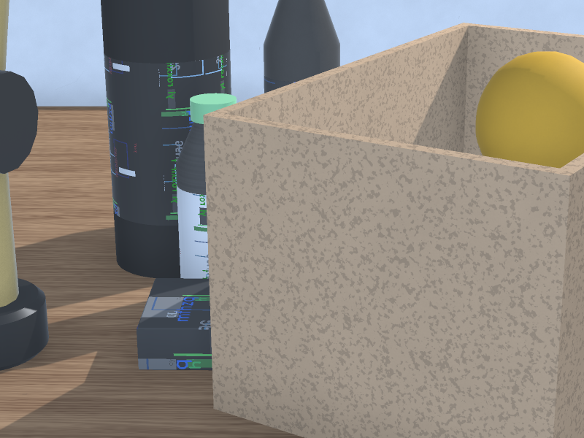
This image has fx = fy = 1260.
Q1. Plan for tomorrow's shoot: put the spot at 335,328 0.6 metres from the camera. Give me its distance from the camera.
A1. 0.641 metres

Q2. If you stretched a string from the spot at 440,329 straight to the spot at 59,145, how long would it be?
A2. 0.692 metres

